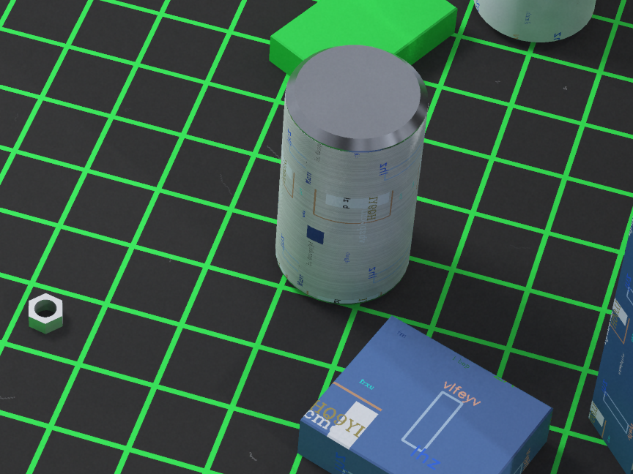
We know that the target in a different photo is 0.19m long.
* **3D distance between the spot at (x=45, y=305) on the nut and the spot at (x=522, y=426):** 0.24m.
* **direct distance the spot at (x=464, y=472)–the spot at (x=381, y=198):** 0.13m.
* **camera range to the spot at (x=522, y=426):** 1.27m.
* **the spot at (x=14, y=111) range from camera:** 1.41m.
